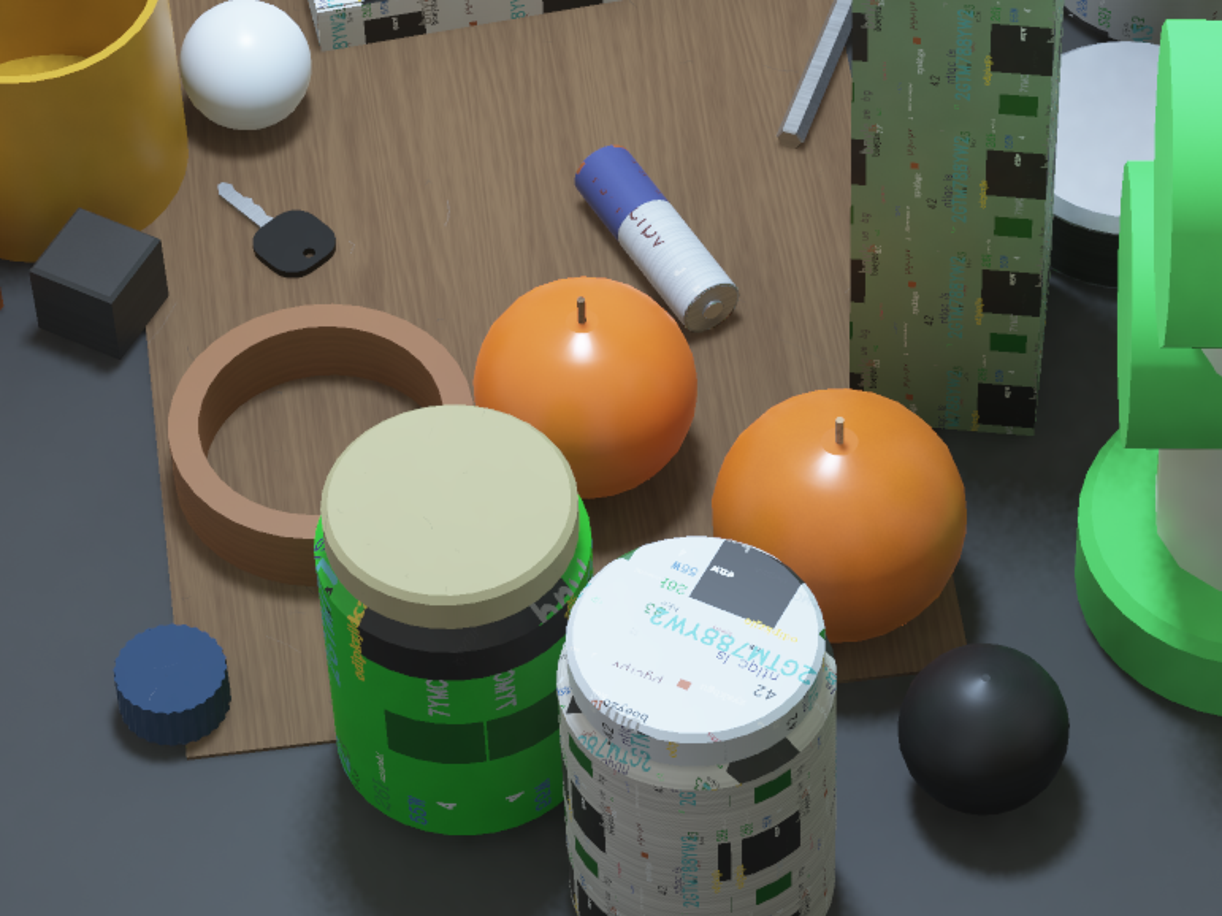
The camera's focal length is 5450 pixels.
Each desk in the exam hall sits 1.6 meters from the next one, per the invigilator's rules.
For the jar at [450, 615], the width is 0.07 meters.
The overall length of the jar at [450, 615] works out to 0.13 meters.
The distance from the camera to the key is 1.77 meters.
